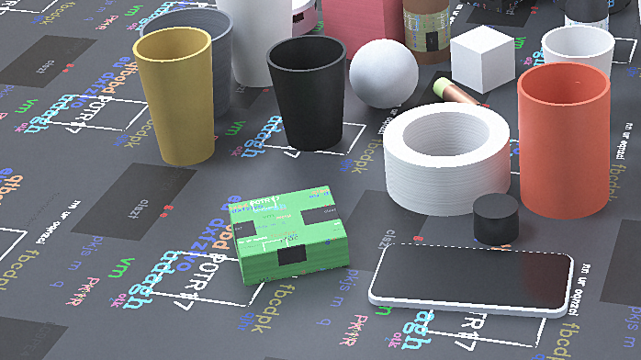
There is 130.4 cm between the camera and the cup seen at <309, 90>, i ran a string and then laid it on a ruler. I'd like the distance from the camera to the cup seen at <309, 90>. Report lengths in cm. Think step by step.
Depth: about 130.4 cm (given)
So the depth is 130.4 cm.
